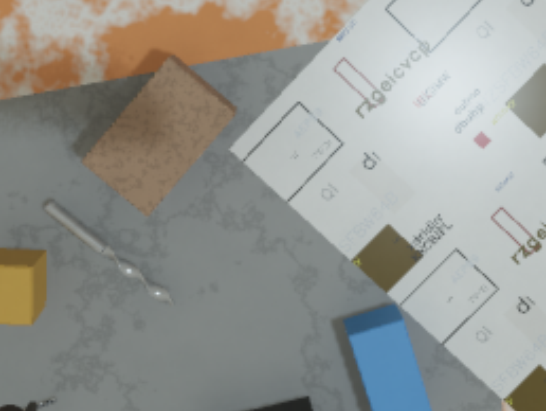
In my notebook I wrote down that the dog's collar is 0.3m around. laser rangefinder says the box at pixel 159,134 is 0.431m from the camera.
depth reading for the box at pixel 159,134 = 0.431m.
